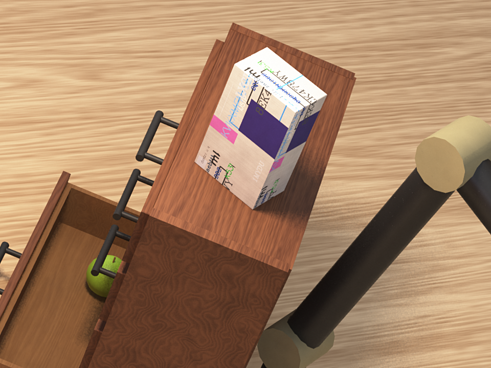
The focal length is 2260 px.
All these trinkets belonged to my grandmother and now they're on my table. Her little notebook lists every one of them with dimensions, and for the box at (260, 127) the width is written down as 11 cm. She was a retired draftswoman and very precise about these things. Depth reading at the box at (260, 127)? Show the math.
Real span = 11.0 cm (from the question)
Opposite edges: (216, 109), (302, 147)
Apparent span = √((302 − 216)² + (147 − 109)²) = 94 px
Distance = focal length × real span / apparent span = 2260 × 11.0 / 94 = 264.5 cm
